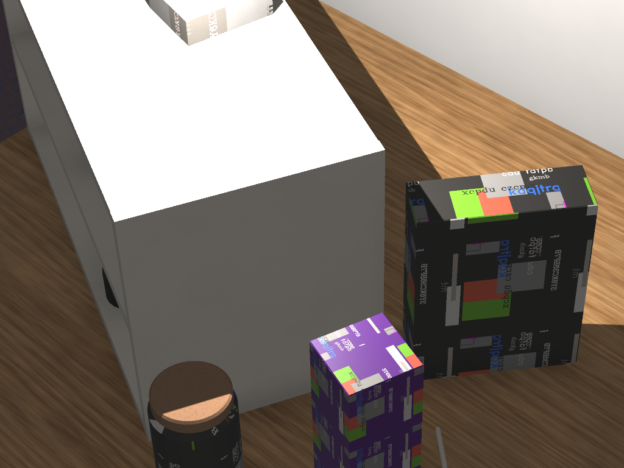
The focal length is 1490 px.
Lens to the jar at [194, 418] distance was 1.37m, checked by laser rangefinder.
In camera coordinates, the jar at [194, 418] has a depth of 1.37m.
